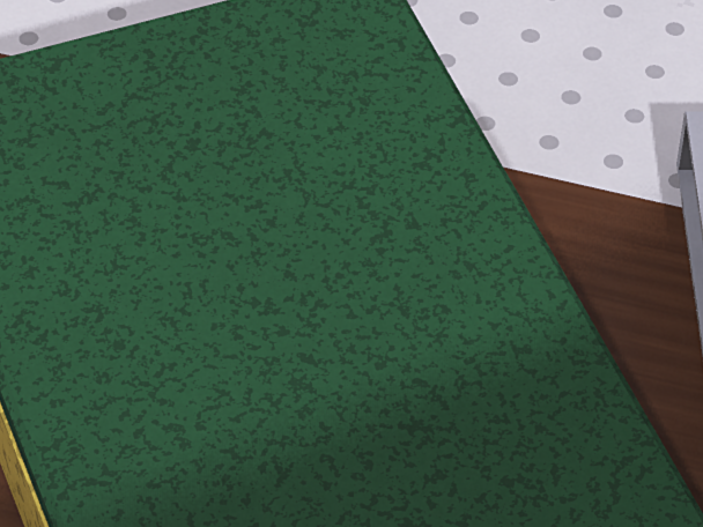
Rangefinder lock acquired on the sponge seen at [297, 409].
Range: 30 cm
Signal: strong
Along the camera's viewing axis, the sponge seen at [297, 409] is 30 cm out.
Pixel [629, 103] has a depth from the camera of 37 cm.
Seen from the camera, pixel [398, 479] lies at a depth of 29 cm.
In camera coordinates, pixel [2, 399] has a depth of 30 cm.
